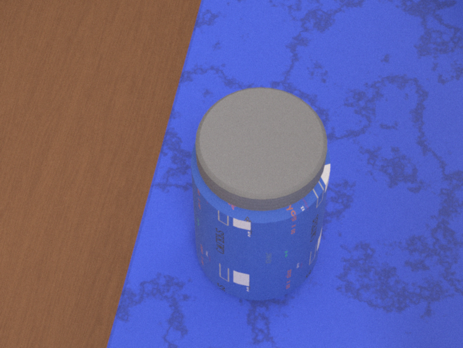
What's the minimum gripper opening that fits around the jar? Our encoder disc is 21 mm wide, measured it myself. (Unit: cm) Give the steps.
Distance from the camera ≈ 56.6 cm
Edges: (193, 193), (326, 193)
Size in the image = 326 - 193 = 133 px
Focal length ≈ 1160 px
True size = distance from the camera · size in the image / focal length = 56.6 · 133 / 1160 = 6.5 cm
